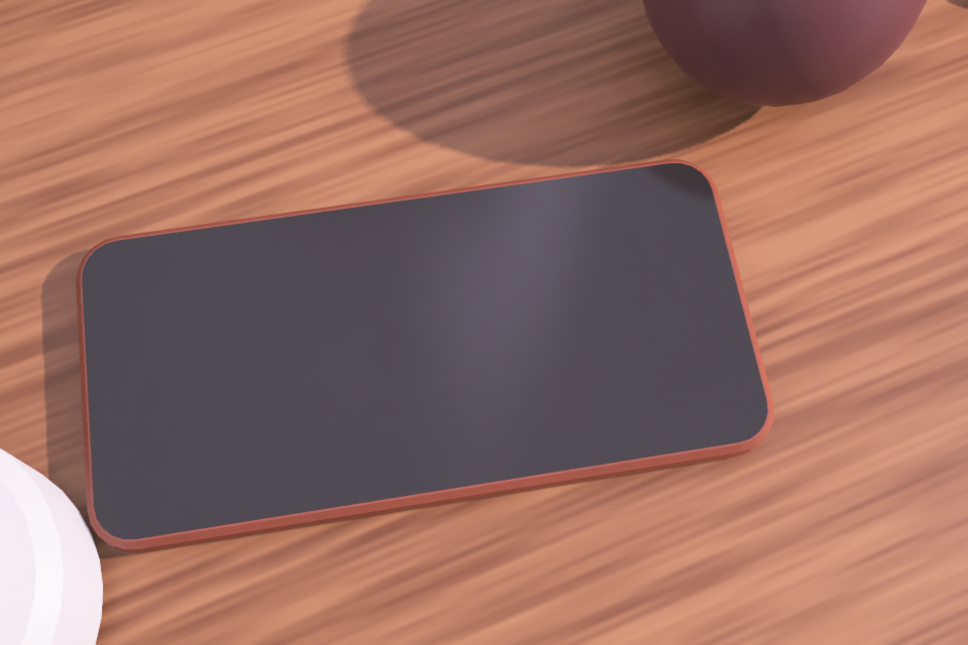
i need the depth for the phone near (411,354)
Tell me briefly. Relative to the camera, the phone near (411,354) sits at a depth of 26.8 cm.
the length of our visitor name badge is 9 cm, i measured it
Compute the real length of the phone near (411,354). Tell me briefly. The overall length of the phone near (411,354) works out to 15.8 cm.
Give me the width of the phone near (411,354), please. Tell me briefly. Measured across, the phone near (411,354) comes to 7.7 cm.
